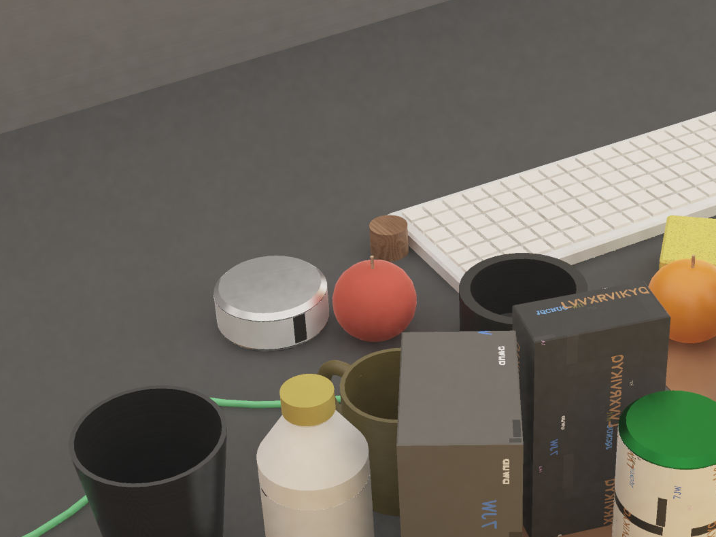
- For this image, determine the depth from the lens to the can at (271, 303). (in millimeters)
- Close to 1077 millimetres.
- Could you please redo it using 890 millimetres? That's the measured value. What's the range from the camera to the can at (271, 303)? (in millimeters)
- The depth is 890 millimetres.
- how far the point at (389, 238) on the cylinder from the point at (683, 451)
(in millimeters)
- 354 millimetres
